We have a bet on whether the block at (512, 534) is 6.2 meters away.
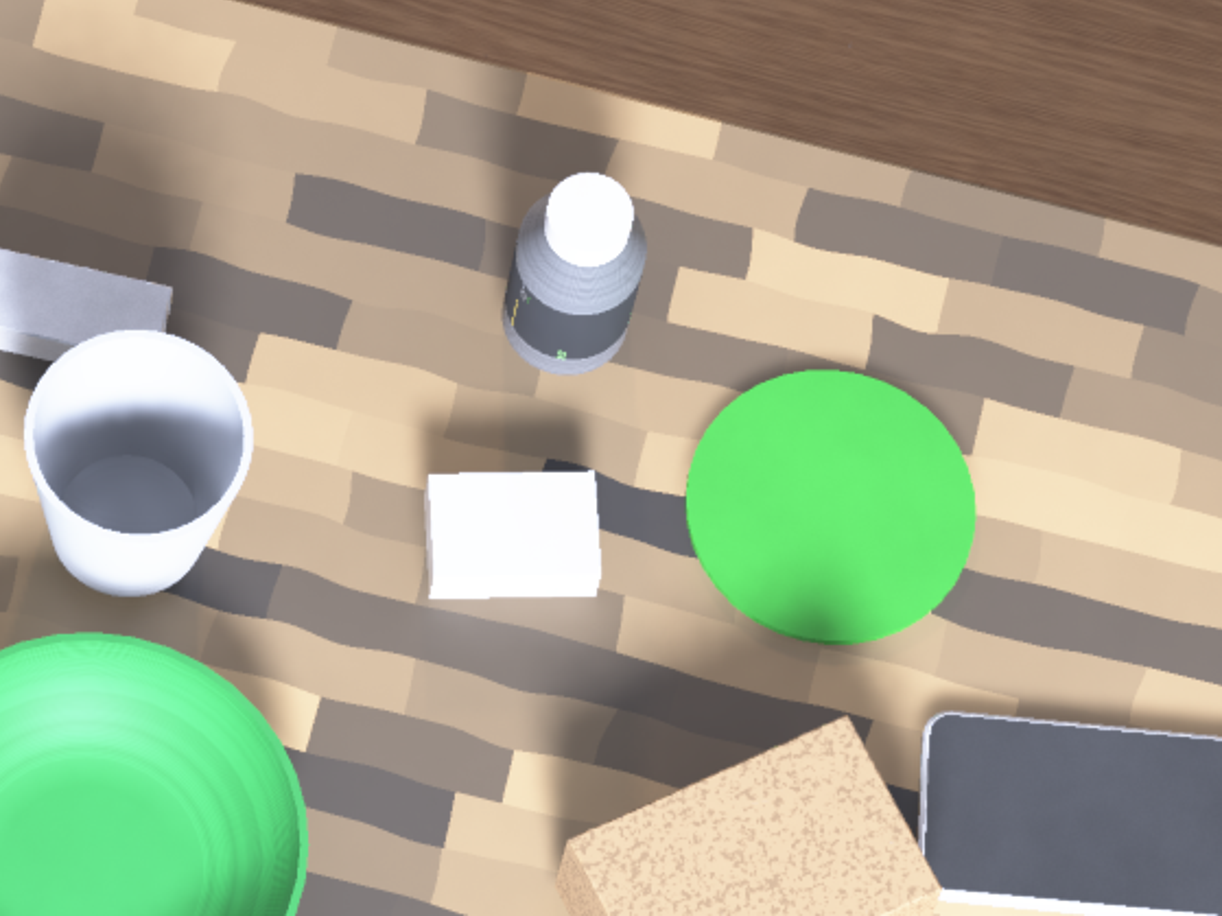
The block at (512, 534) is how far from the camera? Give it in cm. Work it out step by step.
Physical span ≈ 6.0 cm
Endpoints: (427, 536), (598, 533)
Apparent span = sqrt((598 - 427)^2 + (536 - 533)^2) = 171 px
Focal length ≈ 8310 px
Depth = focal length * physical span / apparent span = 8310 * 6.0 / 171 = 291.6 cm
